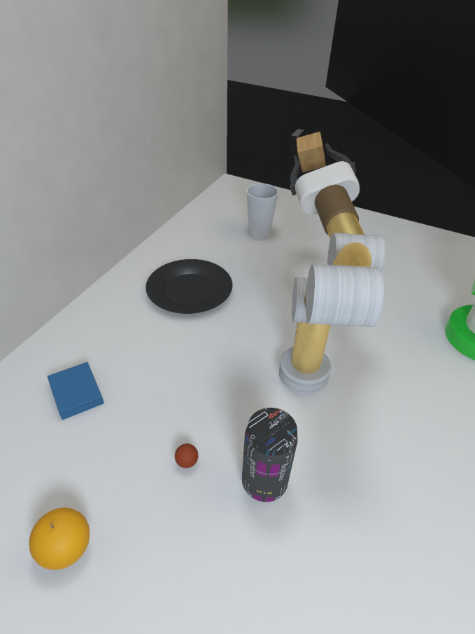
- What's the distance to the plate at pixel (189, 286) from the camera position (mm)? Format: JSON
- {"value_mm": 906}
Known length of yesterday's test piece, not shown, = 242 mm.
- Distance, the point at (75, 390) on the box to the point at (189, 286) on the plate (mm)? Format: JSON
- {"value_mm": 323}
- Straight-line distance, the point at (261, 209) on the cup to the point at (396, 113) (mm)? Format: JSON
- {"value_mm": 3653}
